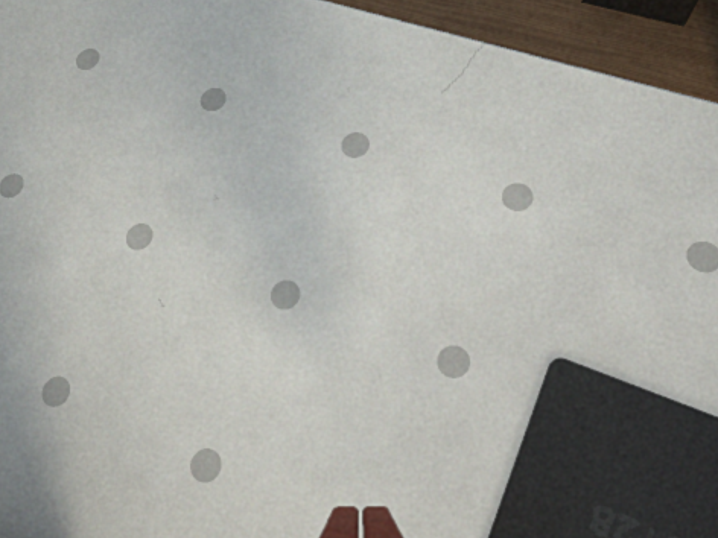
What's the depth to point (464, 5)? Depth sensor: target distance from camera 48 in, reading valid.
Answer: 48 in
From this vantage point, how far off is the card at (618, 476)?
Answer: ~5.6 in
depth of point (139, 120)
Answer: ~7.5 in
